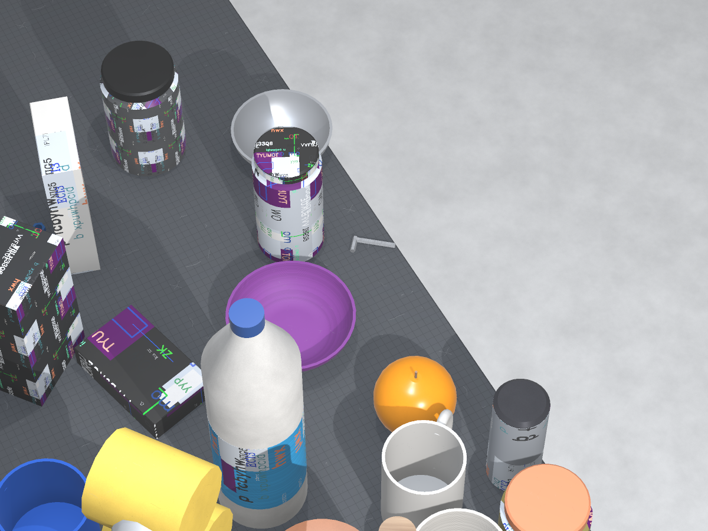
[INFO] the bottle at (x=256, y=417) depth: 1.68m.
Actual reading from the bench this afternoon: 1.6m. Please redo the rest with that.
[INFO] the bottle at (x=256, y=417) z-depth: 1.6m.
